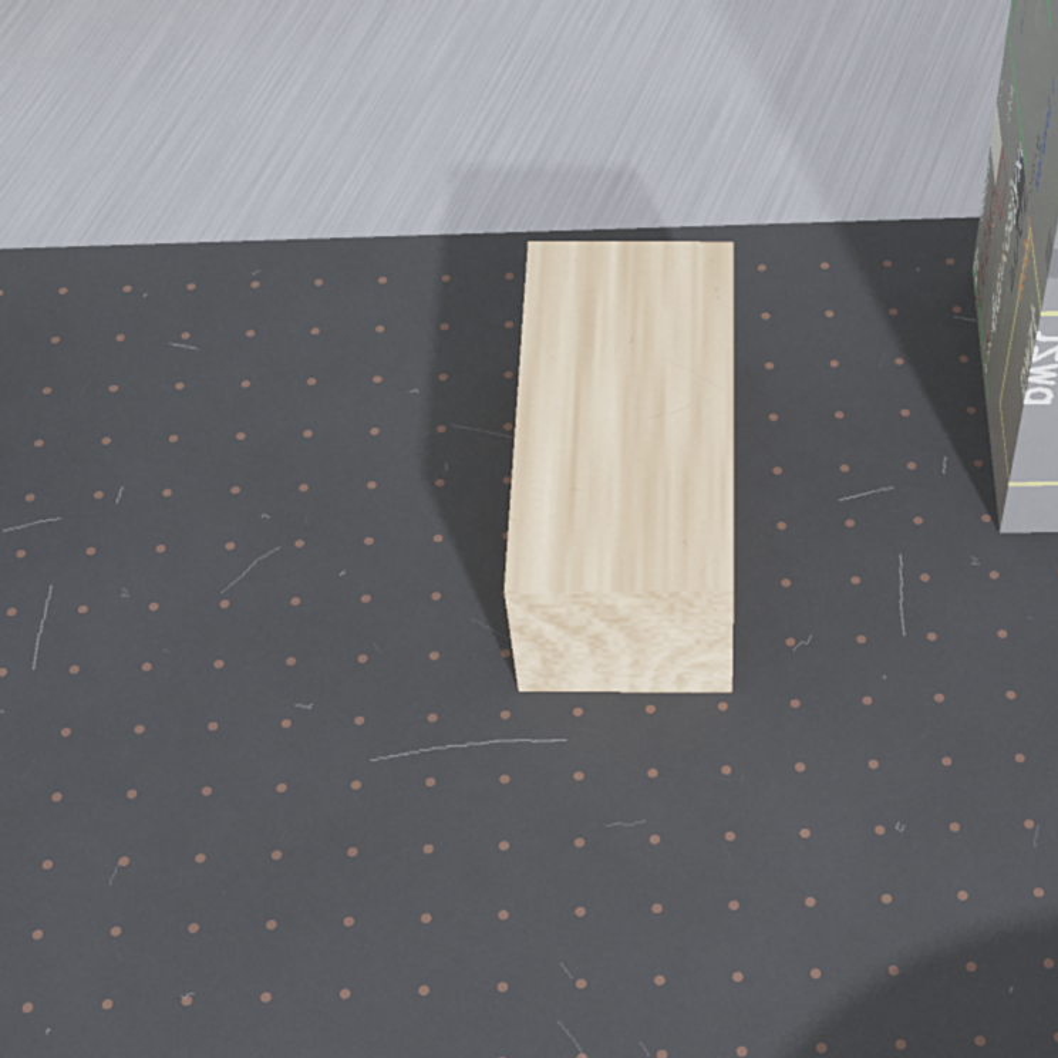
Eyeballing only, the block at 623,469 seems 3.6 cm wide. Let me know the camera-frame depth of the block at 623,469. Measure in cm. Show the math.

Real size ≈ 4.2 cm
Opposite edges: (514, 466), (731, 466)
Apparent size = 731 - 514 = 217 px
Focal length ≈ 2210 px
Distance = focal length * real size / apparent size = 2210 * 4.2 / 217 = 42.8 cm
